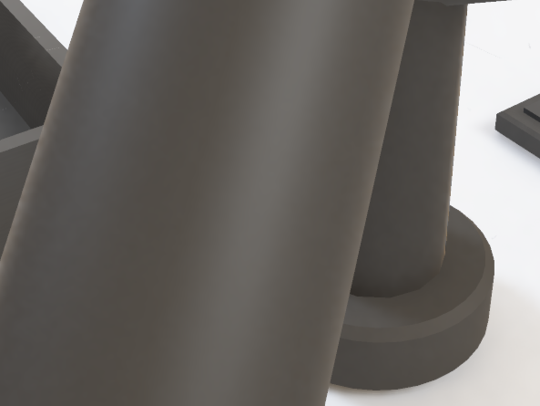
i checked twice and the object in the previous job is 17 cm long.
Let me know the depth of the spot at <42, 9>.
72.3 cm

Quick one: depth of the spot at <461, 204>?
55.7 cm

